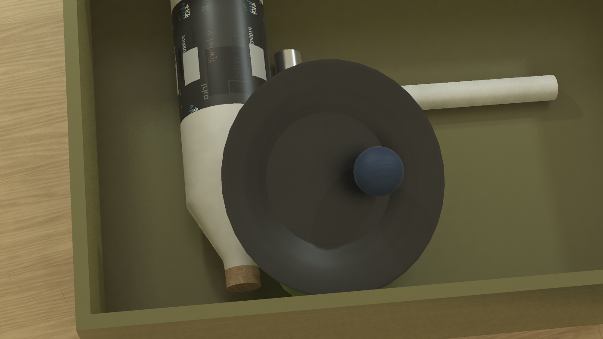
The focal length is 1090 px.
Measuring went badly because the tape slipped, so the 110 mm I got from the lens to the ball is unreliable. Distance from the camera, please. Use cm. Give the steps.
True size ≈ 4.2 cm
Opposite edges: (353, 171), (403, 171)
Size in pixels = 403 - 353 = 50 px
Distance = focal length × true size / size in pixels = 1090 × 4.2 / 50 = 91.6 cm
